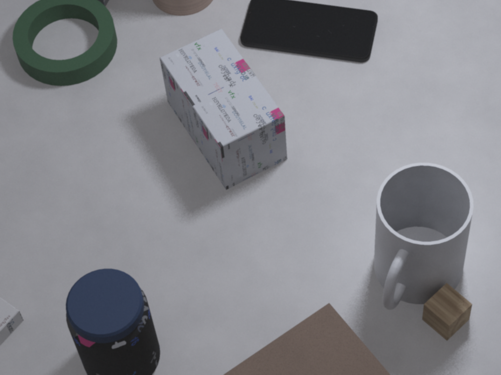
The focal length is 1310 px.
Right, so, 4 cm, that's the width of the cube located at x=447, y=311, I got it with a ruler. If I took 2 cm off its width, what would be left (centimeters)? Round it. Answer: 2 cm
